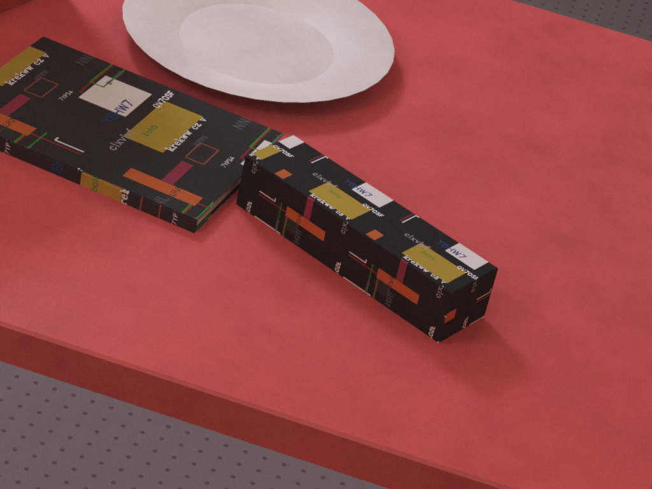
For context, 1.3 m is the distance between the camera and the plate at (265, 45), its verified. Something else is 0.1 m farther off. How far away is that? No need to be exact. That would be 1.4 m.
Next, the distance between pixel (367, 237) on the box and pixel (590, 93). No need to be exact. Straight line: 0.3 m.
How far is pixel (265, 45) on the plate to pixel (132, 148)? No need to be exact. 0.2 m
